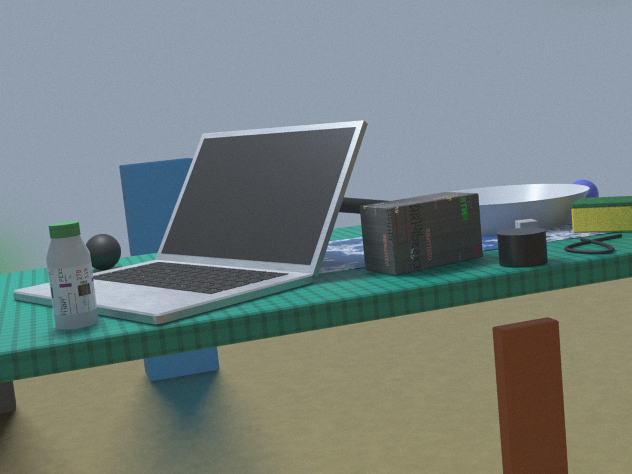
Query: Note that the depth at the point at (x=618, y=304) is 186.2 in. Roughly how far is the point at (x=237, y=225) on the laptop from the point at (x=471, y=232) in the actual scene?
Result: about 11.7 in
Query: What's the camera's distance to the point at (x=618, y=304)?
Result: 186.2 in
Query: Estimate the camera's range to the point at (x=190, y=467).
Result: about 120.9 in
